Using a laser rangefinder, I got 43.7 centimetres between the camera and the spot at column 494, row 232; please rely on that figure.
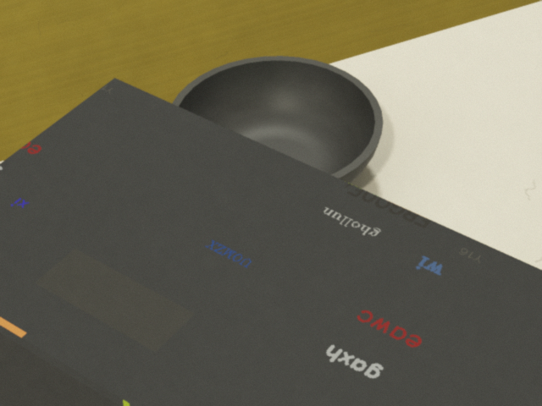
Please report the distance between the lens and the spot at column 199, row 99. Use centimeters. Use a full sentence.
Relative to the camera, the spot at column 199, row 99 sits at a depth of 46.7 centimetres.
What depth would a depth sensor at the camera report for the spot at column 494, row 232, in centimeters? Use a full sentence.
The spot at column 494, row 232 sits 43.7 centimetres from the camera.
